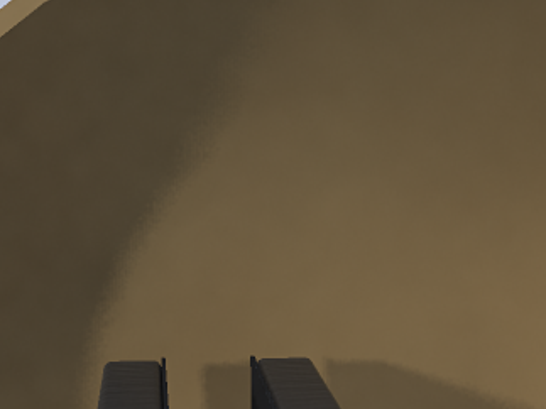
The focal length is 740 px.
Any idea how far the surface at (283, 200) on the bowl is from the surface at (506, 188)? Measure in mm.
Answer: 40
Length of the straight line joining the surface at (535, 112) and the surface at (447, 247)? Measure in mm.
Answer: 30
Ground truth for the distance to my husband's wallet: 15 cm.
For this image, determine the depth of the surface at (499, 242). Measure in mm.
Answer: 148
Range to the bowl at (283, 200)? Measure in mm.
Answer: 140
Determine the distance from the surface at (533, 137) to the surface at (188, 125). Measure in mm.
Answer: 60
